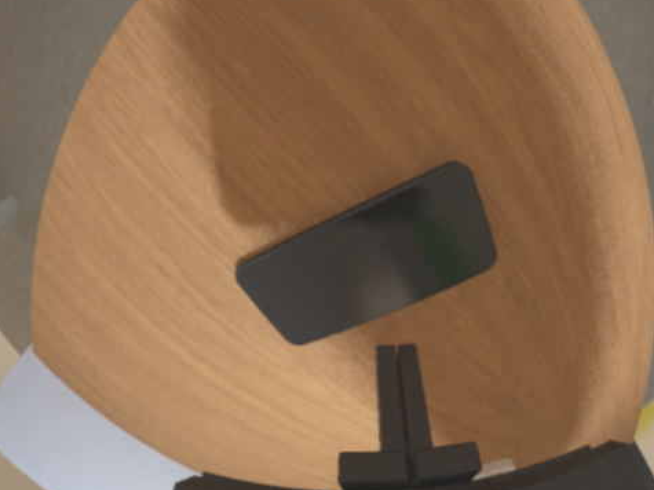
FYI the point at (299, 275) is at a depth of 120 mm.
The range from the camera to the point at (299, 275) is 120 mm.
